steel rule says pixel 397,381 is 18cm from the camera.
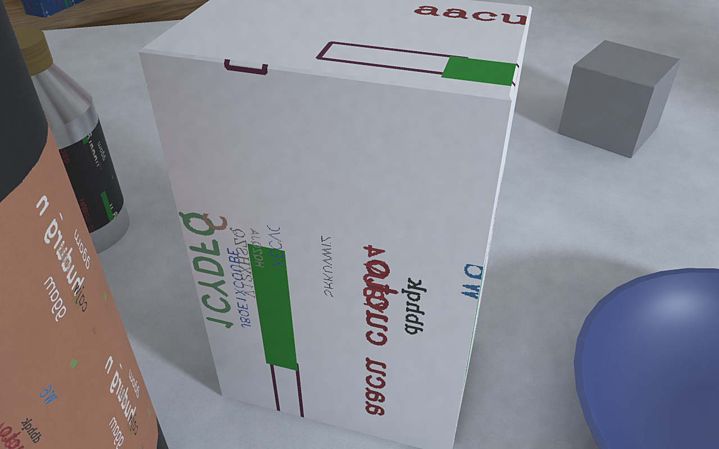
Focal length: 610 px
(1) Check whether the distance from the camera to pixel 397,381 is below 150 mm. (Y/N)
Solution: N.
